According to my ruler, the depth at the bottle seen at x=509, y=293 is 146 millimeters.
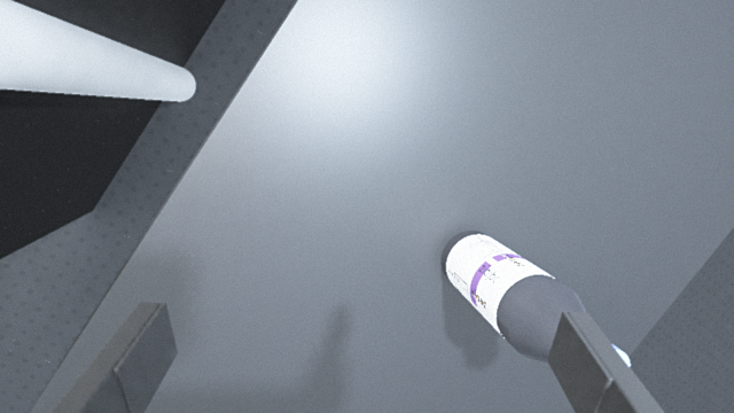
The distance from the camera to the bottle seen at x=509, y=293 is 146 millimeters.
